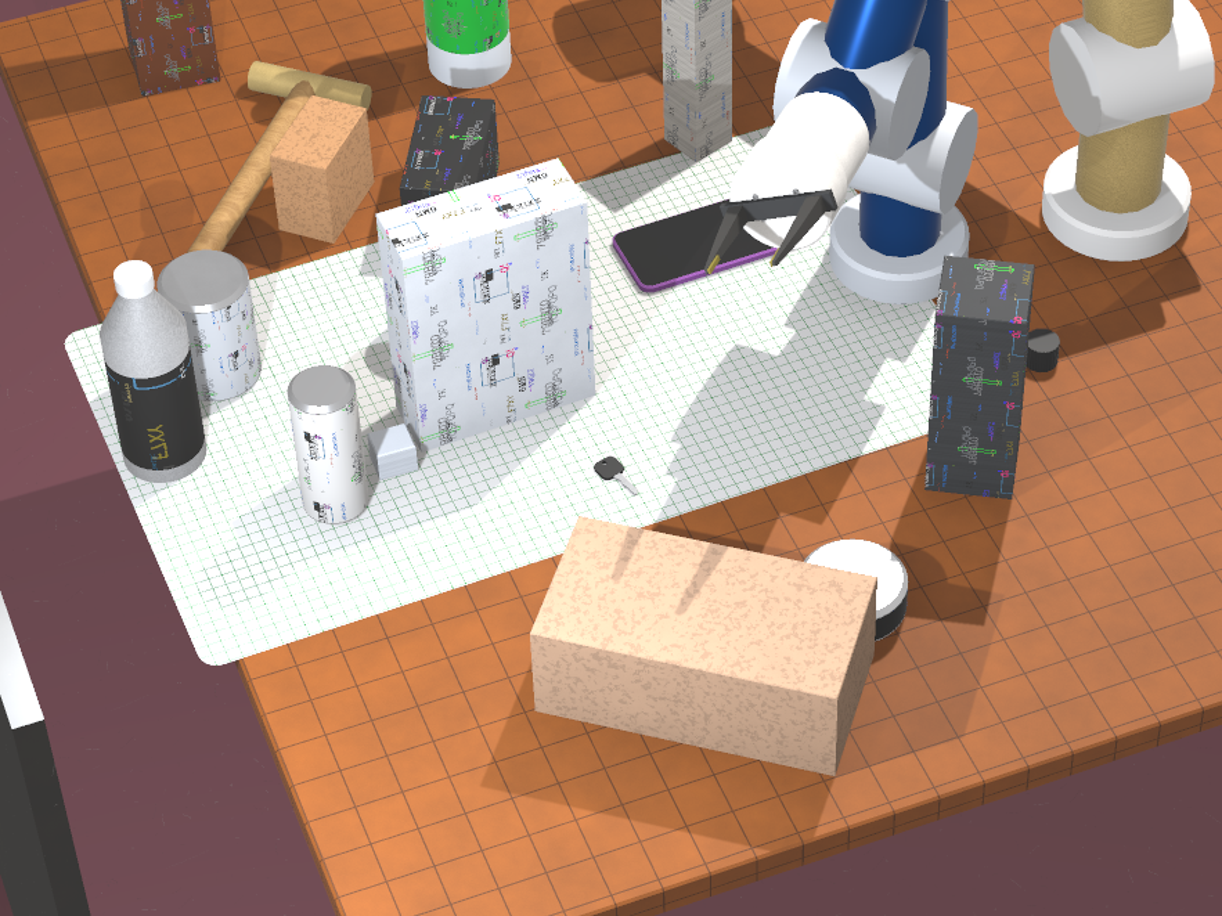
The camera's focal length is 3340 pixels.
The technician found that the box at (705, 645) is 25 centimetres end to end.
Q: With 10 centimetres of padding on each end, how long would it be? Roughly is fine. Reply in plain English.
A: That would be 45 centimetres.
